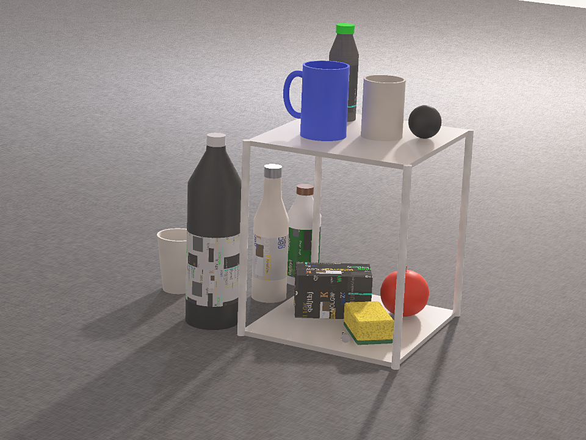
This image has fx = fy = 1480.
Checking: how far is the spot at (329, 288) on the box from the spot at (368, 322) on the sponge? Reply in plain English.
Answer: About 0.12 m apart.
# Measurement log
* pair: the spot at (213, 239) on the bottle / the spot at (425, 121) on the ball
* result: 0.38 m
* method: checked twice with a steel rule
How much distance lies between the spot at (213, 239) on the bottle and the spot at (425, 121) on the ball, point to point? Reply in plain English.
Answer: It comes to 0.38 m.
